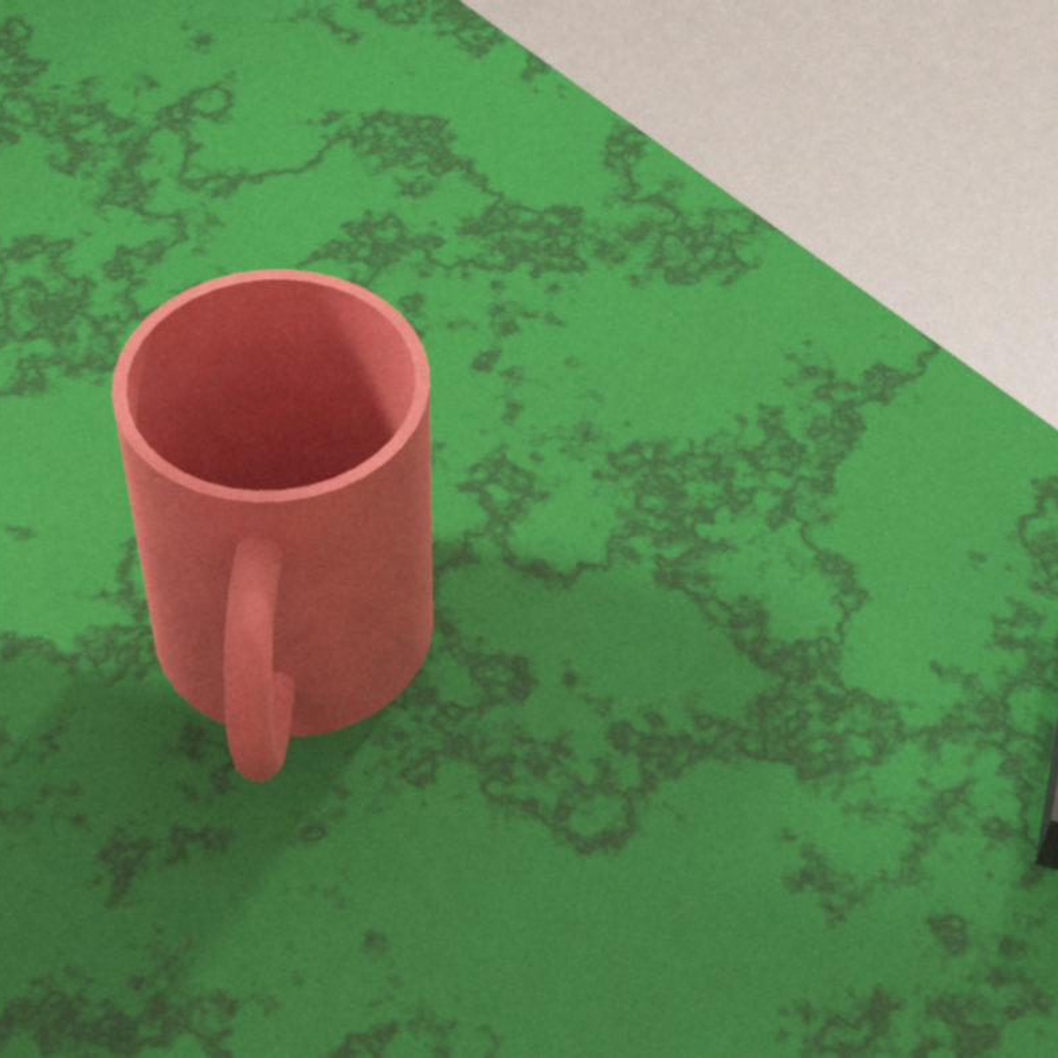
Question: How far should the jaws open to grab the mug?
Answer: 66 mm

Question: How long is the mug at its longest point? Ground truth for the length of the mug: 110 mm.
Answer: 110 mm

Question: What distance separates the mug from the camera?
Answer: 497 mm

